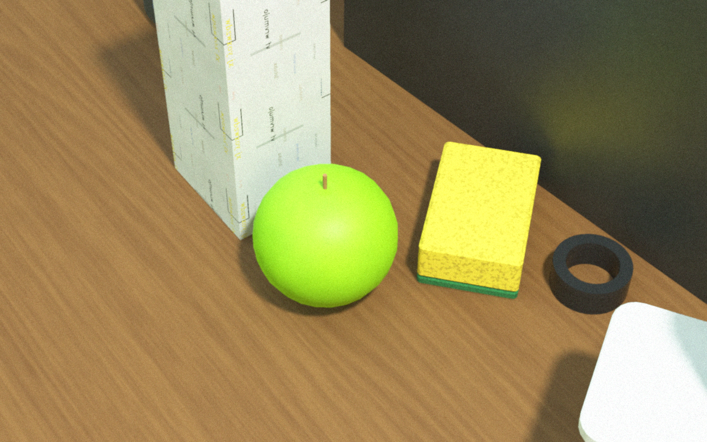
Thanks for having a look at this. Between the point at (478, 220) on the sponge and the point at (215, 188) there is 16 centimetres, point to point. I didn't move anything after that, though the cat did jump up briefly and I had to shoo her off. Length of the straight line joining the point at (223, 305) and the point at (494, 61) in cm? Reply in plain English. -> I get 22.2 centimetres.
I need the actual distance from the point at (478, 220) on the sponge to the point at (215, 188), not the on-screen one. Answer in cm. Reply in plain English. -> I get 16 centimetres.
